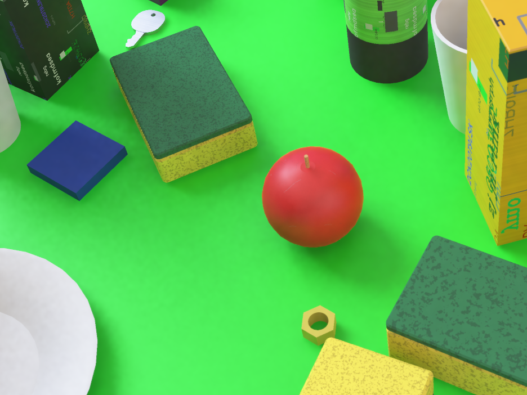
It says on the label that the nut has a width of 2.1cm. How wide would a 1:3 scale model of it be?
0.7cm.
